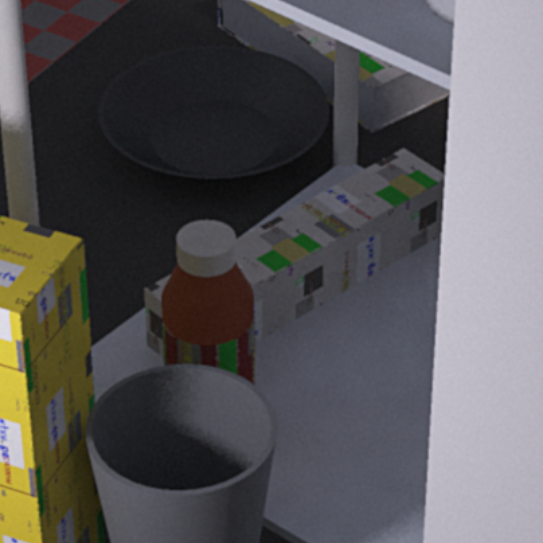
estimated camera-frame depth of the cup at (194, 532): 104.6 centimeters
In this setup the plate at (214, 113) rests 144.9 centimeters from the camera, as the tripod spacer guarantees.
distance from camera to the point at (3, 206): 138 centimeters
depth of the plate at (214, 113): 144.9 centimeters
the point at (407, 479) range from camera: 118.5 centimeters
